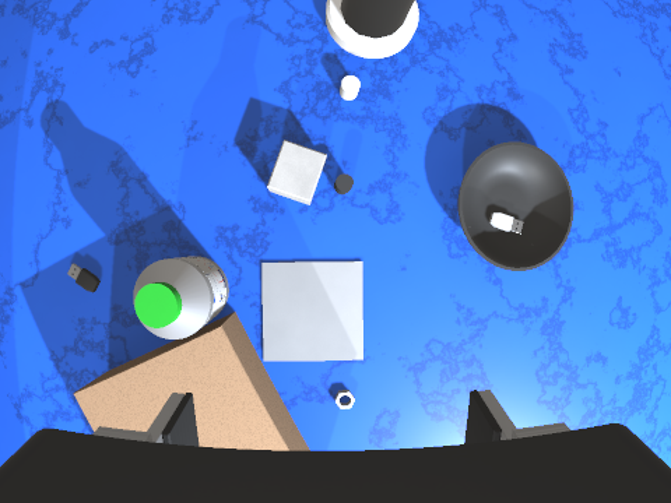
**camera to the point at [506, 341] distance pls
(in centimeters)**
45 cm

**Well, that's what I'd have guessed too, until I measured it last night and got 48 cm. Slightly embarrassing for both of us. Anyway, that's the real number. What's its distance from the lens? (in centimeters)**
48 cm

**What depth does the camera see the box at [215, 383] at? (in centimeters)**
38 cm

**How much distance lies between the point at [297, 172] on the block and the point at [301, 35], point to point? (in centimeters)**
15 cm

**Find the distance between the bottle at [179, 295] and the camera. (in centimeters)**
34 cm

